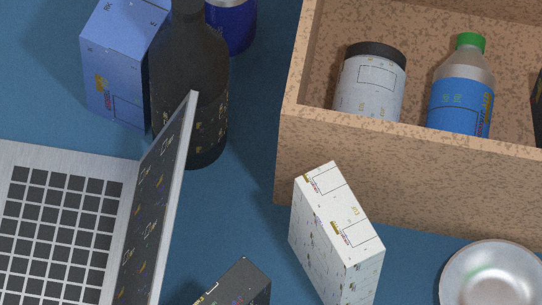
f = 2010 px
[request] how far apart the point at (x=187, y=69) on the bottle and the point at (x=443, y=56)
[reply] 0.36 m
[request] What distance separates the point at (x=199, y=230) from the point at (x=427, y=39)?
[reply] 0.32 m
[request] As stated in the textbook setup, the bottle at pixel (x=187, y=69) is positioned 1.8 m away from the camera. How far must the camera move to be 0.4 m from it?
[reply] 1.4 m
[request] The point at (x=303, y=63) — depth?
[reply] 1.8 m
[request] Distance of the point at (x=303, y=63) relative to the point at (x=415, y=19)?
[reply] 0.29 m
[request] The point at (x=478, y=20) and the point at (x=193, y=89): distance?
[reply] 0.38 m
